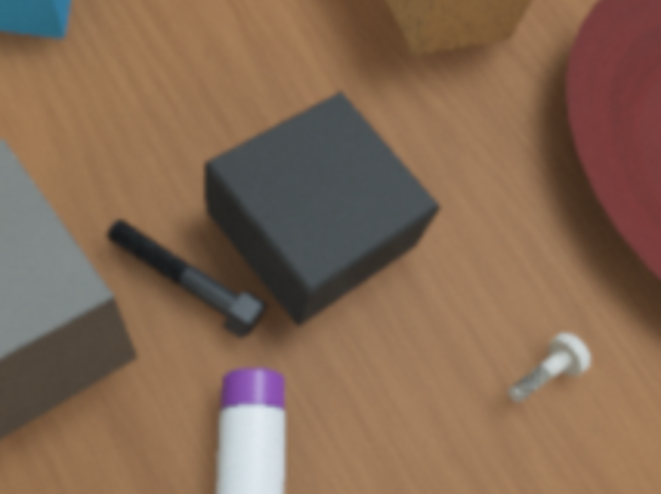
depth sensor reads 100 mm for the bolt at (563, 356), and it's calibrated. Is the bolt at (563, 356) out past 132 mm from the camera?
No.
